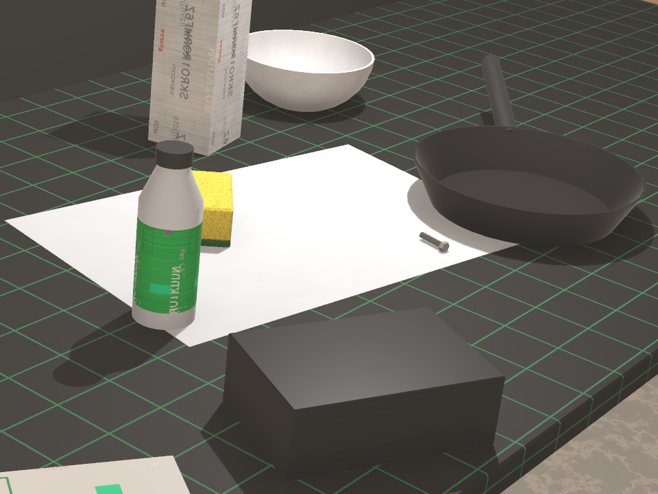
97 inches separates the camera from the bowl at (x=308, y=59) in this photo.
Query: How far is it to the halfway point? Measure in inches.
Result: 48.5 inches
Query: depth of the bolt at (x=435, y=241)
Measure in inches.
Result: 75.6 inches
